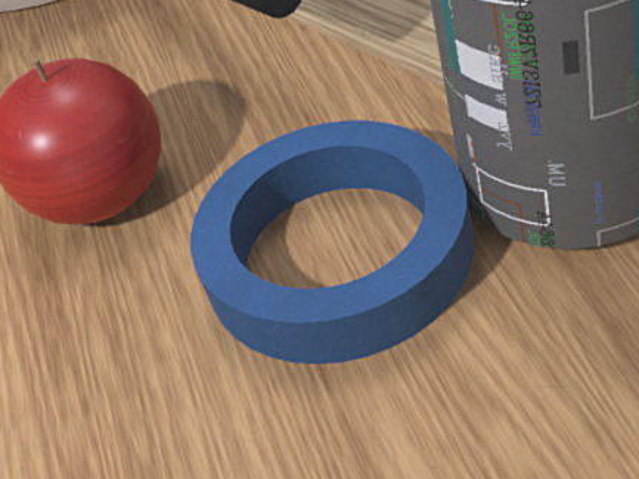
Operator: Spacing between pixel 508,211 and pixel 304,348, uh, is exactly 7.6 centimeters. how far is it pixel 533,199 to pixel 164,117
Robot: 17.3 centimeters
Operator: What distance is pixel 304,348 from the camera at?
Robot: 33.3 centimeters
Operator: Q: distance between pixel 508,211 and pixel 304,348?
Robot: 7.6 centimeters
